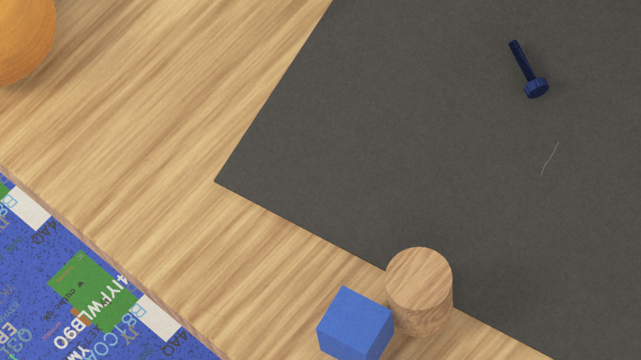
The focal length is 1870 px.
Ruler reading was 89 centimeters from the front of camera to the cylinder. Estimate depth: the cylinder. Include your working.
Depth = 89.0 cm (your figure)
So the depth is 89.0 cm.
